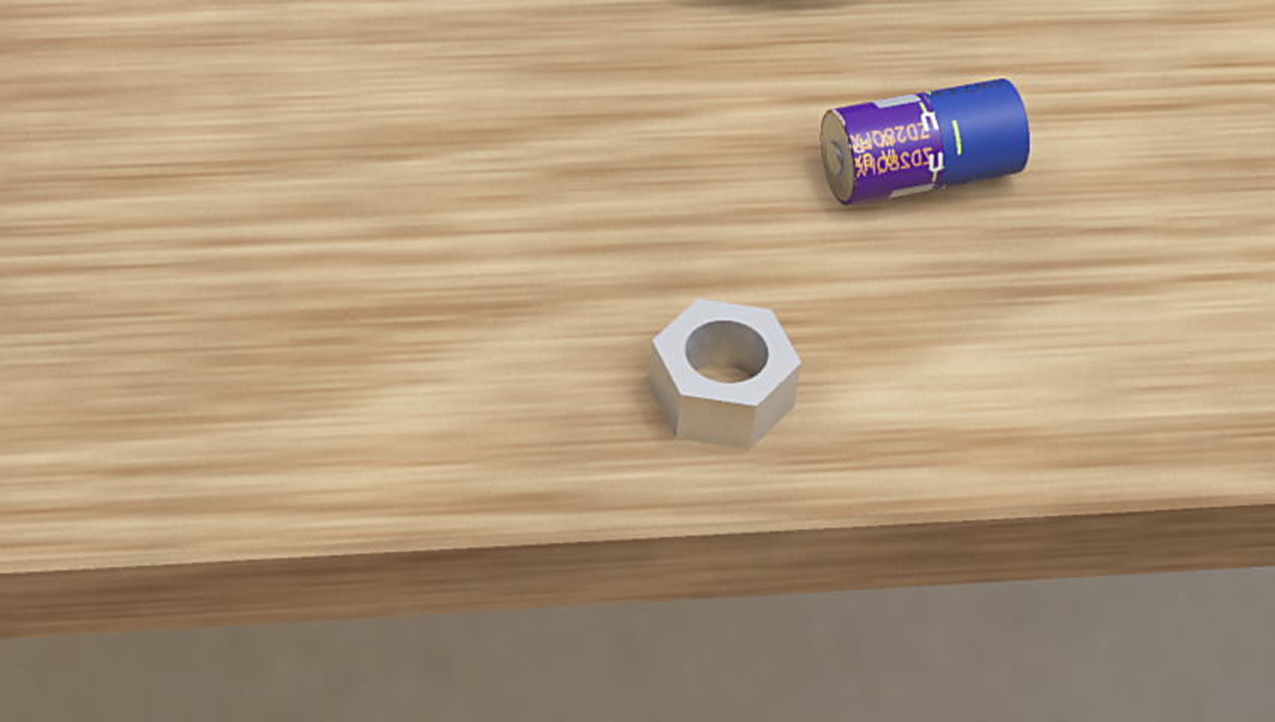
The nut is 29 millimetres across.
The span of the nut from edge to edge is 29 millimetres.
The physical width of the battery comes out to 20 millimetres.
